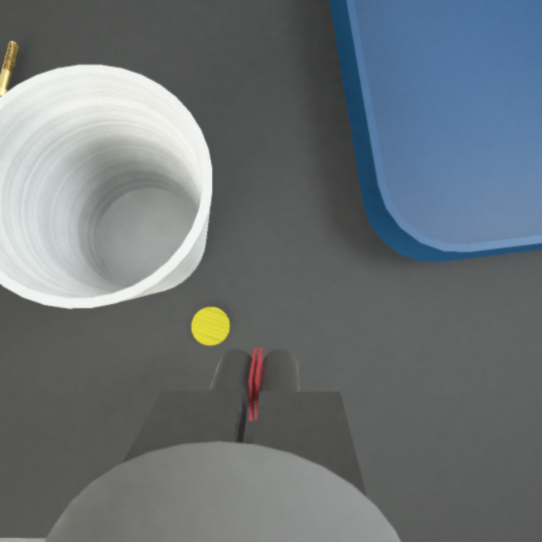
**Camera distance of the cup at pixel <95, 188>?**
19.6 cm

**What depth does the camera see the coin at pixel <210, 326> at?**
20.9 cm

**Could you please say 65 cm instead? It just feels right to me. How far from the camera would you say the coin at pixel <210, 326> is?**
20.9 cm

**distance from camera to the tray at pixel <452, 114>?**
22.8 cm

